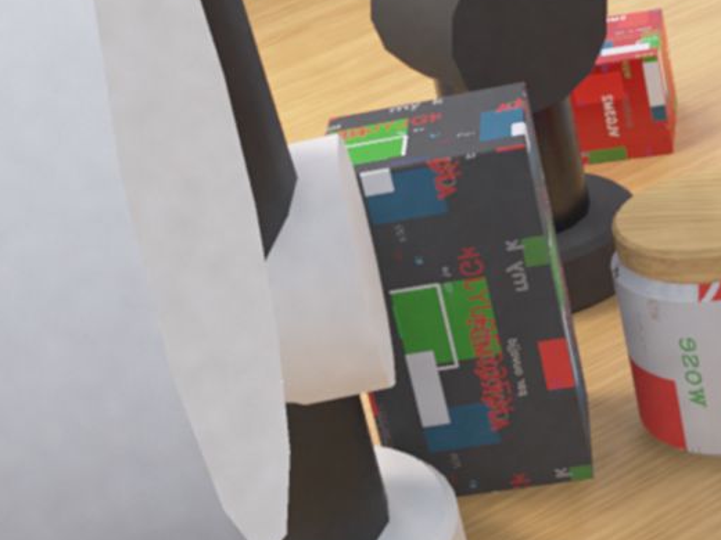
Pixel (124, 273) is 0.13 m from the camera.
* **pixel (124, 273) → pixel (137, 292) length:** 0.002 m
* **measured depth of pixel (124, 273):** 0.13 m
